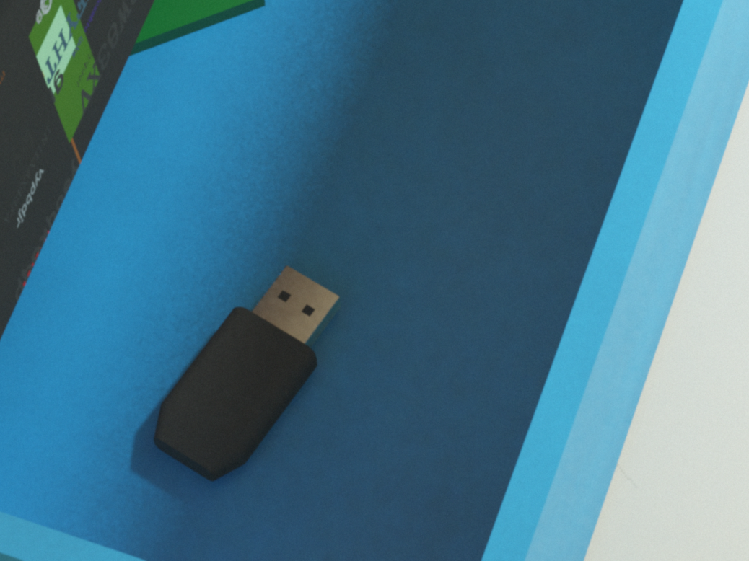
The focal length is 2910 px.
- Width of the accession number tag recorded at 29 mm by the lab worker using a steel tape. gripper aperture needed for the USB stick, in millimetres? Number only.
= 19
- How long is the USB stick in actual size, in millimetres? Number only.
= 42
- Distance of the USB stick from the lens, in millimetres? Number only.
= 523
